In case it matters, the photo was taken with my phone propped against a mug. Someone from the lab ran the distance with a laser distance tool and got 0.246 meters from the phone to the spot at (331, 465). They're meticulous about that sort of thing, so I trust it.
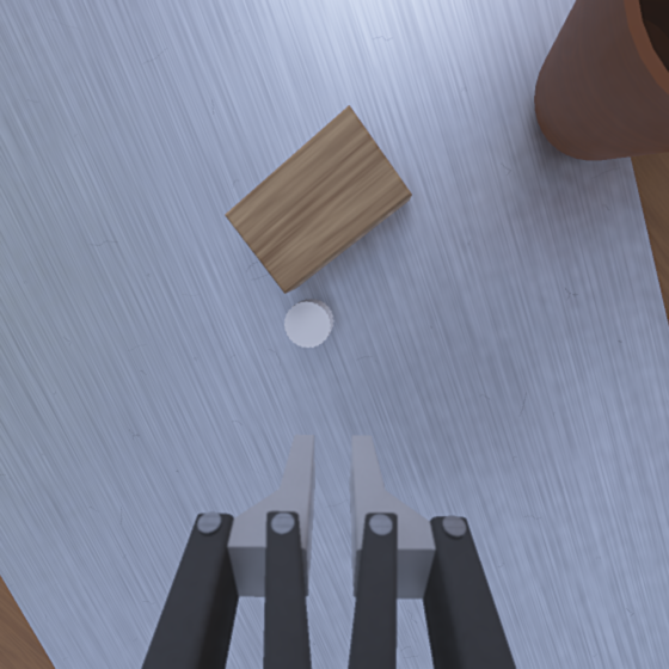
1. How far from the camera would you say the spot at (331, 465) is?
It's 0.246 meters, as stated.
